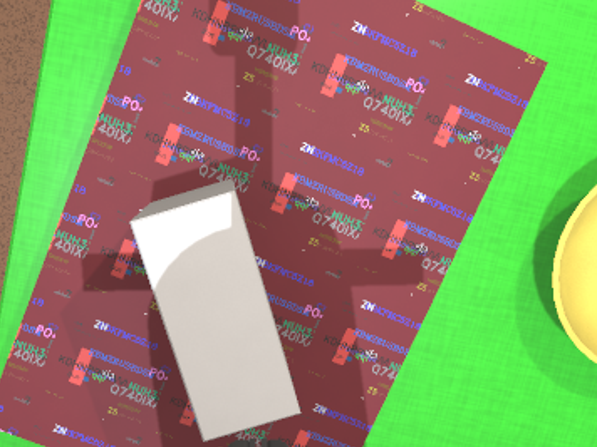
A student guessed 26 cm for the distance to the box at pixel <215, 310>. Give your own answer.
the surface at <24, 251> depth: 30 cm
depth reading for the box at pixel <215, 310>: 22 cm
